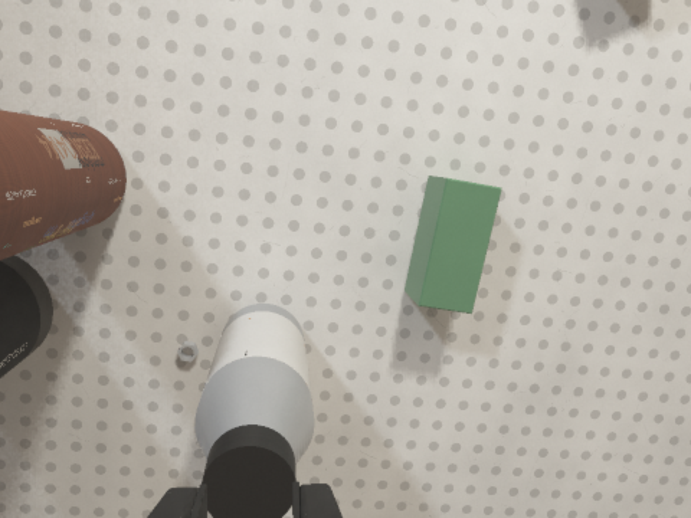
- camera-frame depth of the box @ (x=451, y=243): 25.4 cm
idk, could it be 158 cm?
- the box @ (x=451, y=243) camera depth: 25.4 cm
